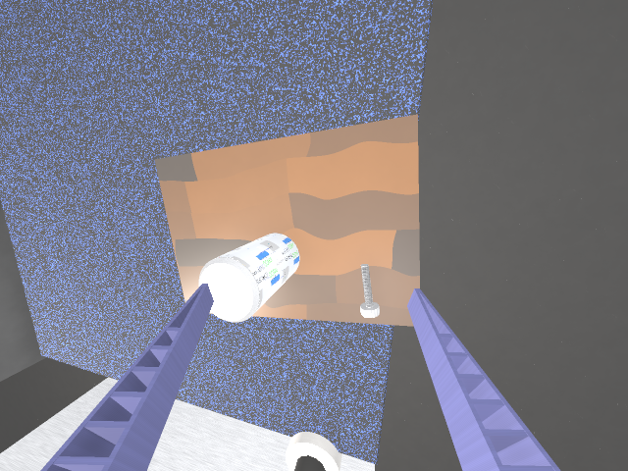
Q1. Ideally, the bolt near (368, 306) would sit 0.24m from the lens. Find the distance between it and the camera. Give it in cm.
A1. 29.7 centimeters

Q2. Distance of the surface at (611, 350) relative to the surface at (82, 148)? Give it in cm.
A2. 156.7 centimeters

